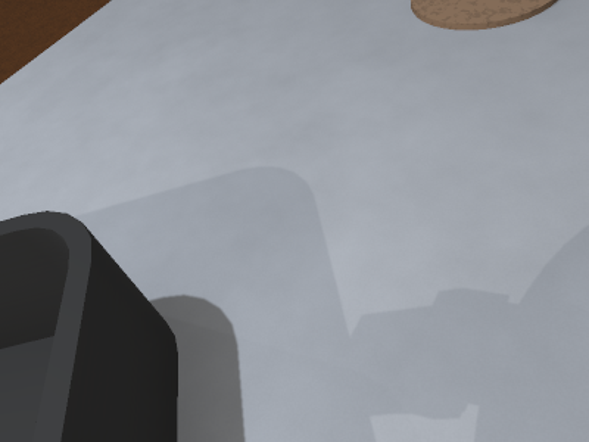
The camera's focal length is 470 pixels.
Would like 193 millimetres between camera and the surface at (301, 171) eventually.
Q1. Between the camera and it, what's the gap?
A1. approx. 249 millimetres

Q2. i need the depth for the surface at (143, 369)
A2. approx. 155 millimetres

